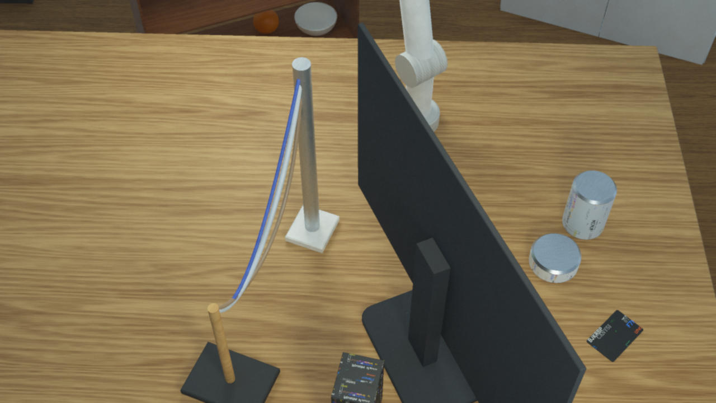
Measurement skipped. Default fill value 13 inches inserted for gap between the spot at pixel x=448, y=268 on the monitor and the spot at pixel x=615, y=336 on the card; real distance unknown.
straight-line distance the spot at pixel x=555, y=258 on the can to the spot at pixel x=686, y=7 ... 69.8 inches
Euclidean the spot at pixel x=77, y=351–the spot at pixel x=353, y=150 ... 24.3 inches
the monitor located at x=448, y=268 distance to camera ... 48.9 inches
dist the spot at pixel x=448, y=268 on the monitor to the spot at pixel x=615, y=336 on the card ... 16.1 inches
